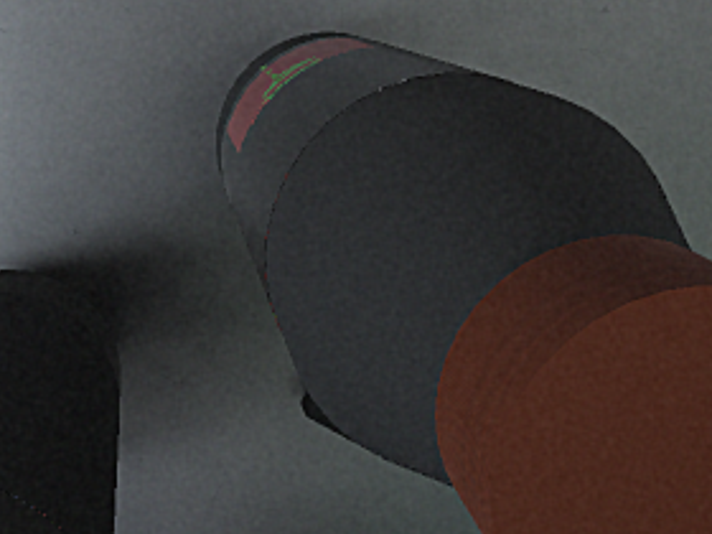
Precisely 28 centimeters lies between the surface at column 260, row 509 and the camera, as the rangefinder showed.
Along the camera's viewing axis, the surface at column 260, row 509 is 28 centimeters out.
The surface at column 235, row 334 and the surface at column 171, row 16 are 8.7 centimeters apart.
